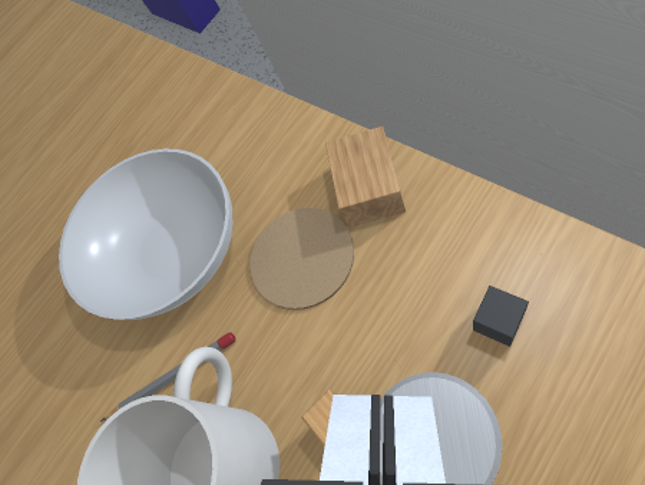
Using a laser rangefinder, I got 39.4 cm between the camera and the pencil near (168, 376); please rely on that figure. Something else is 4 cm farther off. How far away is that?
43.4 cm
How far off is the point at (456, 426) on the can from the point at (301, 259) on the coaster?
18.4 cm
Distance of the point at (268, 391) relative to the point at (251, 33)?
179.6 cm
